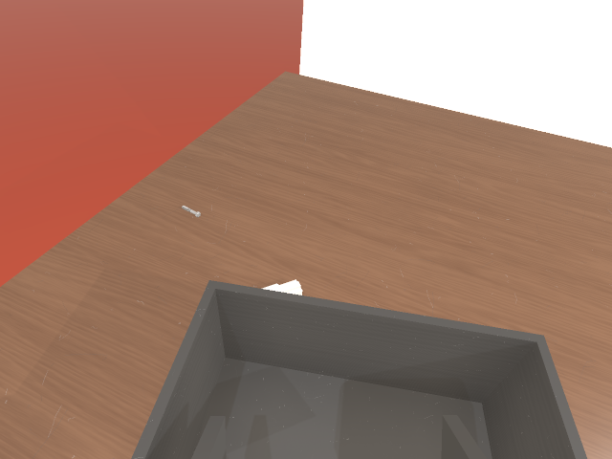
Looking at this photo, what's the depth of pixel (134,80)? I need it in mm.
2211 millimeters
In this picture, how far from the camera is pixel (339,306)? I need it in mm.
199 millimeters
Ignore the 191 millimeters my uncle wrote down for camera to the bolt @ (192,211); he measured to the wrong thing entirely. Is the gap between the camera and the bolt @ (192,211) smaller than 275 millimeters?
No
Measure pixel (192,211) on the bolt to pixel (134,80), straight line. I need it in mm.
2226 millimeters
